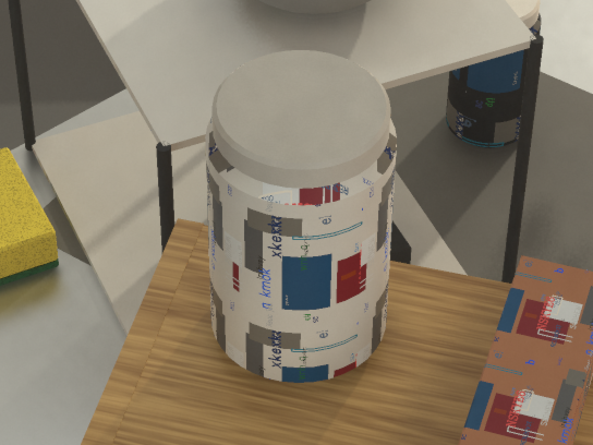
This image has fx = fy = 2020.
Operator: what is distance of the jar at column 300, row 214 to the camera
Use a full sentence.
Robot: The jar at column 300, row 214 is at a depth of 87.7 cm.
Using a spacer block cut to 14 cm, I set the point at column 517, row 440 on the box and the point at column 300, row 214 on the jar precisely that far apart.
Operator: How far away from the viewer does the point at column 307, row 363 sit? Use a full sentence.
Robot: The point at column 307, row 363 is at a depth of 95.9 cm.
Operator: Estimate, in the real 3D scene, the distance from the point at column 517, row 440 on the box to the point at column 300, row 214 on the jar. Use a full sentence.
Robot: A straight line from the point at column 517, row 440 on the box to the point at column 300, row 214 on the jar would be 14 cm long.
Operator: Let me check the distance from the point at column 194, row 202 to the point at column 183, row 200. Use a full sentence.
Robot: The segment joining the point at column 194, row 202 and the point at column 183, row 200 has a length of 0.8 cm.
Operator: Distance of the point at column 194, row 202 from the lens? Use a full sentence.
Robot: The camera is separated from the point at column 194, row 202 by 147.2 cm.
